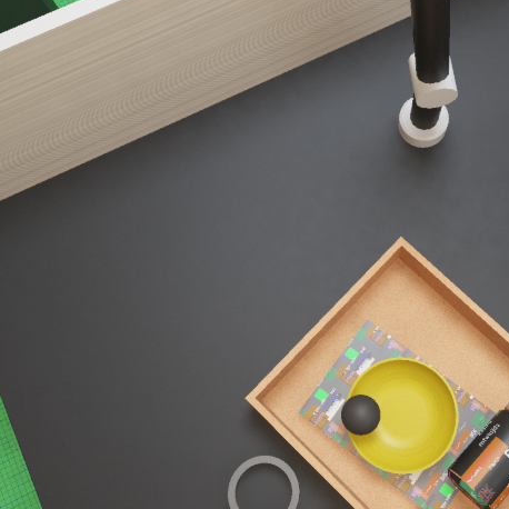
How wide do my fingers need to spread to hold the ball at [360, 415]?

about 5 cm

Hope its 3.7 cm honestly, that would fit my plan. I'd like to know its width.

about 5 cm

